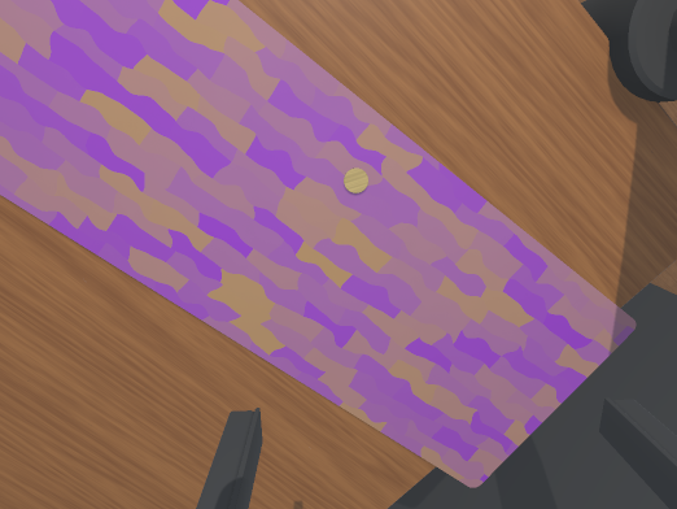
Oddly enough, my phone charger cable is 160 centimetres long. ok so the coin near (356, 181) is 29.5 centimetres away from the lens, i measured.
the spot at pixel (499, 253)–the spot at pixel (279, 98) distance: 18.6 centimetres
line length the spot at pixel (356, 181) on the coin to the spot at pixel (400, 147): 3.7 centimetres
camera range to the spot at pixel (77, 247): 30.4 centimetres
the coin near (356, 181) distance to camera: 29.5 centimetres
